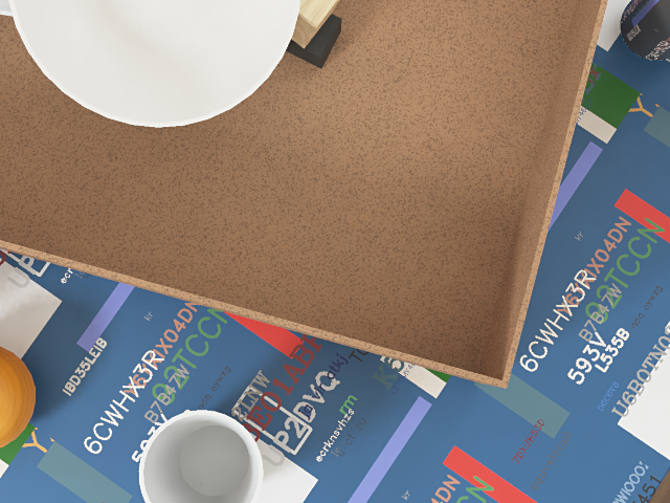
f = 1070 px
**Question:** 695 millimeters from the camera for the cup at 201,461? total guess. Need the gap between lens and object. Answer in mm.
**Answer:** roughly 781 millimeters

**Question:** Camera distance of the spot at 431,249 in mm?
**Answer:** roughly 798 millimeters

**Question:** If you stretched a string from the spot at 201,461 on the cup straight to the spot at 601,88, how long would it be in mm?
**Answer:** roughly 410 millimeters

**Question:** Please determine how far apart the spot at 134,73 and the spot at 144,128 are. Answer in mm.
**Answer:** roughly 77 millimeters

